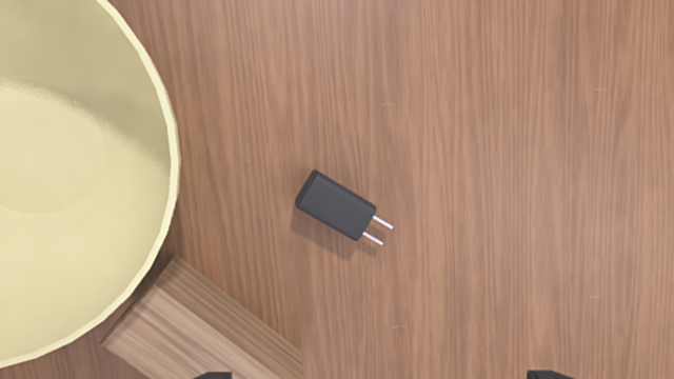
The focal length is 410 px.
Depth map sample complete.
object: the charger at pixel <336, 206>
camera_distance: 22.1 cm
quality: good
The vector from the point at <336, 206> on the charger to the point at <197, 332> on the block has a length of 9.2 cm.
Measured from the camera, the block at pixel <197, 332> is 19.4 cm away.
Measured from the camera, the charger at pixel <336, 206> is 22.1 cm away.
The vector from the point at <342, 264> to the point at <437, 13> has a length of 15.9 cm.
